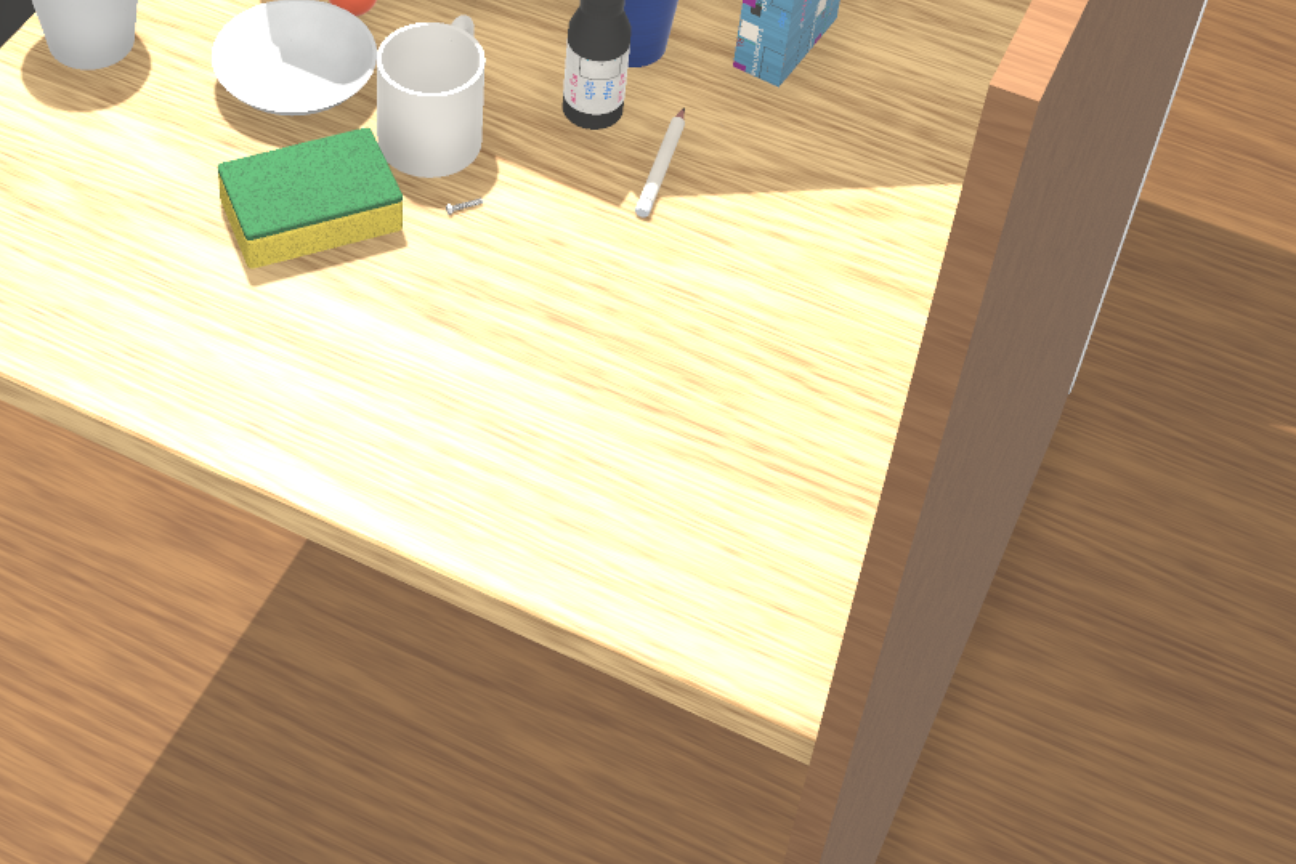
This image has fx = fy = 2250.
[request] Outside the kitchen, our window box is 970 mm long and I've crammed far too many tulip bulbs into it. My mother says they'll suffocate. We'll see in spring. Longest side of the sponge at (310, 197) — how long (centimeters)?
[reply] approx. 11 centimeters
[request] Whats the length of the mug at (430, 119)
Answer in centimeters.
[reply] approx. 10 centimeters
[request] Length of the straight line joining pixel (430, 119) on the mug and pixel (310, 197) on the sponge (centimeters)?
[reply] approx. 10 centimeters
